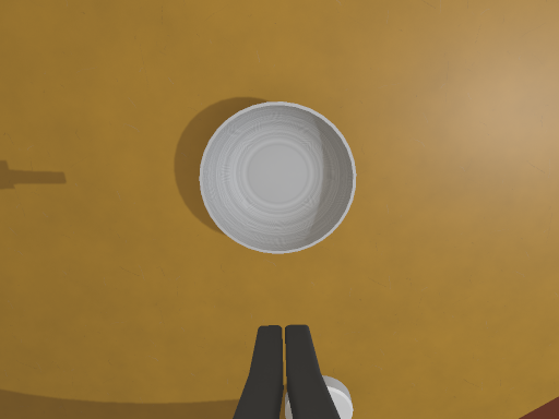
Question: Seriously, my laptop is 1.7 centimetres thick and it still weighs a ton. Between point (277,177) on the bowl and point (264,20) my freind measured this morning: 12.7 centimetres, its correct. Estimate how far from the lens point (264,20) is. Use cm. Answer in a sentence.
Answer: It's 27.5 centimetres away.

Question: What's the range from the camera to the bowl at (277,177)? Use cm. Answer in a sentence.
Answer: The depth is 31.4 centimetres.

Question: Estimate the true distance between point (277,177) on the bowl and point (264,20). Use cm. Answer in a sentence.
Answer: You said it's 12.7 centimetres.

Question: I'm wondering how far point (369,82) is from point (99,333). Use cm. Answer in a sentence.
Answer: I get 37 centimetres.

